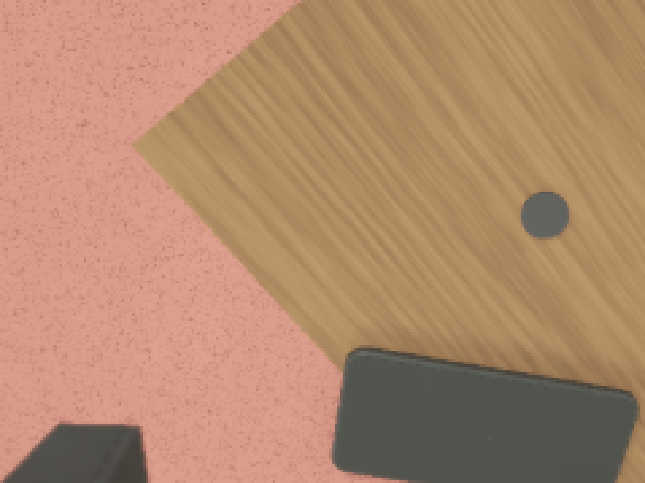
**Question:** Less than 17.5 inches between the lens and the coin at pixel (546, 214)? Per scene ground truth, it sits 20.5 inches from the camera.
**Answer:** no

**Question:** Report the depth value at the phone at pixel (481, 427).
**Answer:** ~22.3 inches

